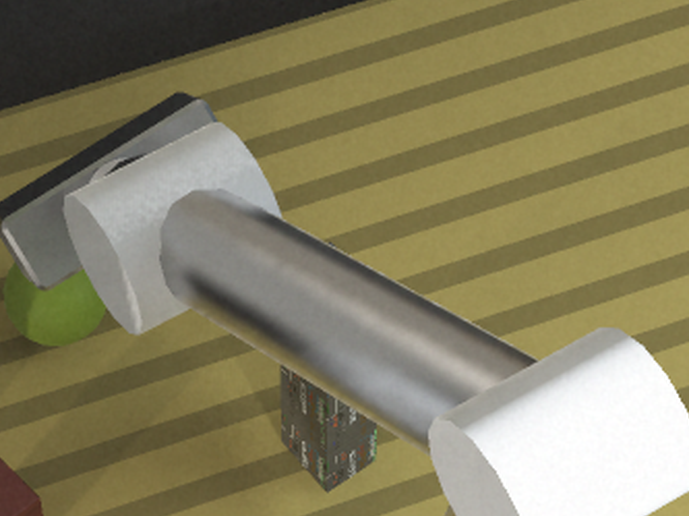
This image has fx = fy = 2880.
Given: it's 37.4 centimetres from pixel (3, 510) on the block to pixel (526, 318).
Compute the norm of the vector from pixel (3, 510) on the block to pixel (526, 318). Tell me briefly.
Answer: Straight-line distance, pixel (3, 510) on the block to pixel (526, 318): 37.4 centimetres.
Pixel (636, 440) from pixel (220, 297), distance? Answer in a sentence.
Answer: The 3D distance between pixel (636, 440) and pixel (220, 297) comes to 25.7 centimetres.
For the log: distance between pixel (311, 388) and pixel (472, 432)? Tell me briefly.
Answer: Straight-line distance, pixel (311, 388) to pixel (472, 432): 58.8 centimetres.
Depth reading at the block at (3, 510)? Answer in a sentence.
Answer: The range from the camera to the block at (3, 510) is 175 centimetres.
